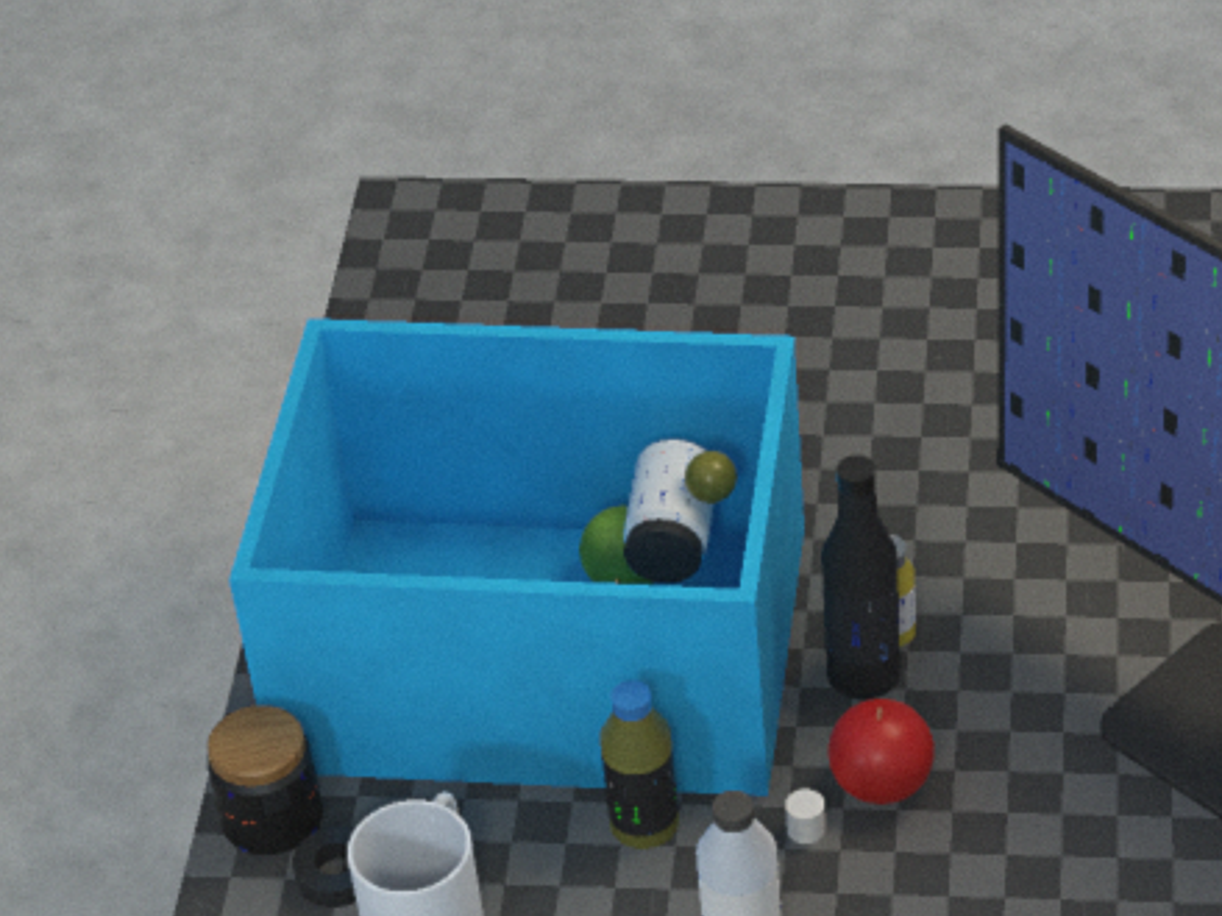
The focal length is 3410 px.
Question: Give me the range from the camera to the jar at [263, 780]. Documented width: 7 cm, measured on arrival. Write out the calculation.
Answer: Physical span ≈ 7.0 cm (from the question)
Opposite edges: (216, 791), (313, 768)
Span in pixels = √((313 - 216)² + (791 - 768)²) = 100 px
Depth = focal length × physical span / span in pixels = 3410 × 7.0 / 100 = 238.7 cm
